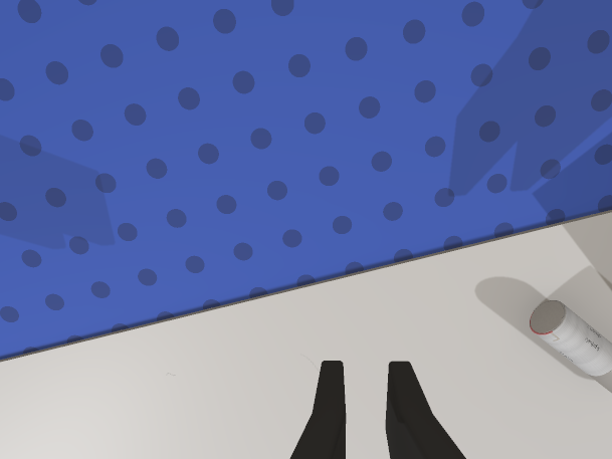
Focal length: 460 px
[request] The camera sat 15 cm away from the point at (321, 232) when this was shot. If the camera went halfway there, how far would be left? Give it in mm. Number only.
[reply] 75
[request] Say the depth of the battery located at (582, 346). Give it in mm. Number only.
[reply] 149
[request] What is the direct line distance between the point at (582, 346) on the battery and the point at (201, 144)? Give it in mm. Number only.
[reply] 138
